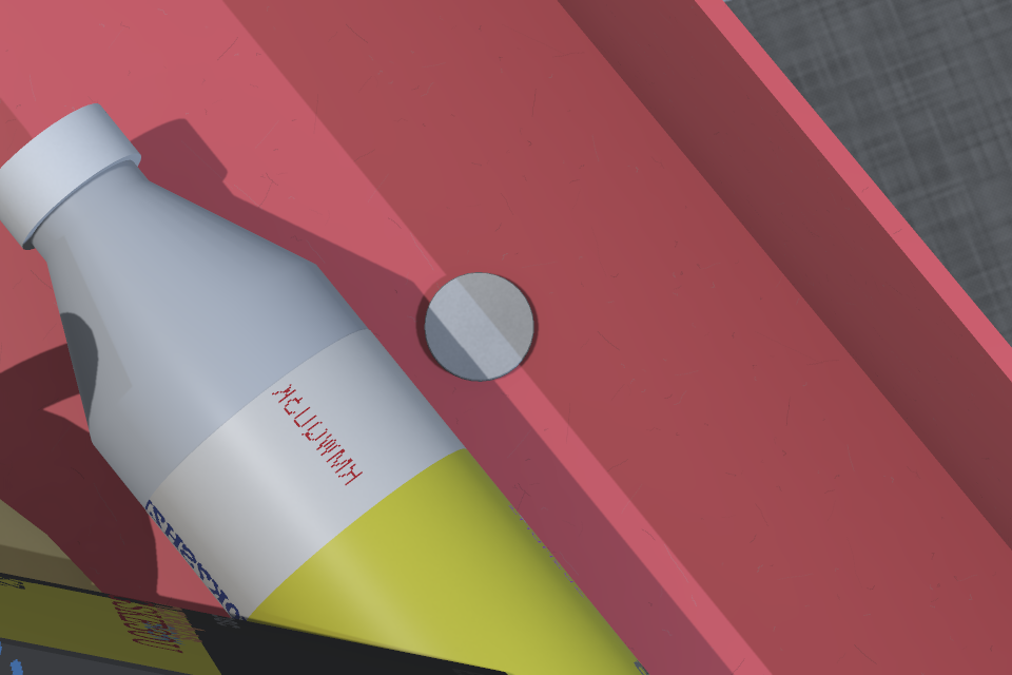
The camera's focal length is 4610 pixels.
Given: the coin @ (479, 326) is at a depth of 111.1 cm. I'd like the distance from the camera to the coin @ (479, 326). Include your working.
Depth = 111.1 cm (given)
There's nothing to calculate: the depth is 111.1 cm.
